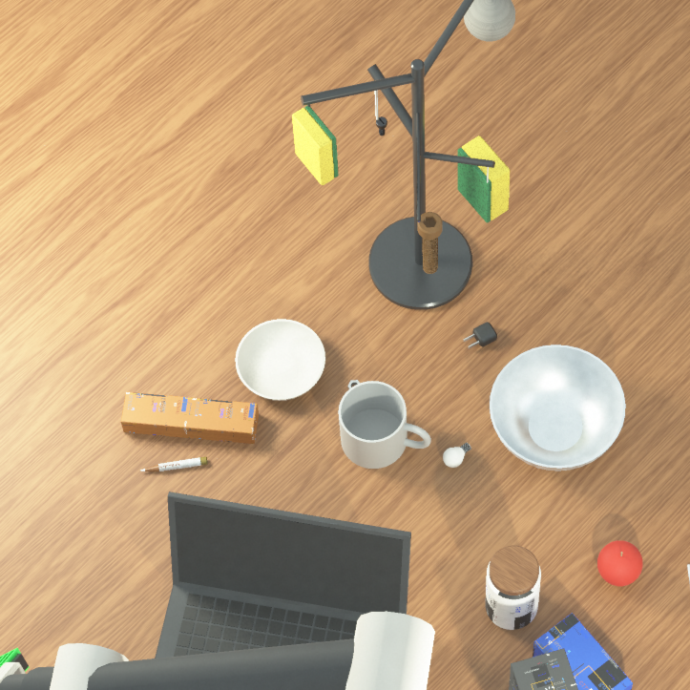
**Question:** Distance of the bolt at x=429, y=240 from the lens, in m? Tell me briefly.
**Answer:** 3.09 metres from the camera.

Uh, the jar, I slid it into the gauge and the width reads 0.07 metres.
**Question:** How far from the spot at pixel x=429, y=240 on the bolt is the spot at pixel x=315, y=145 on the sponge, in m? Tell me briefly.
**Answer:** Straight line: 0.2 metres.

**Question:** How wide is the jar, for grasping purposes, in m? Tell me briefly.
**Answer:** 0.07 metres wide.

